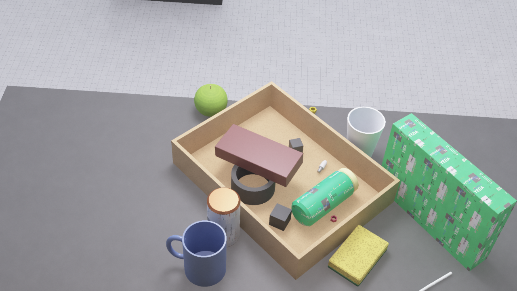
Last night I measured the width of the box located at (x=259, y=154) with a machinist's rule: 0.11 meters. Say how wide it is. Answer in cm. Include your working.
Actual size = 11.0 cm, as given
Answer: 11.0 cm
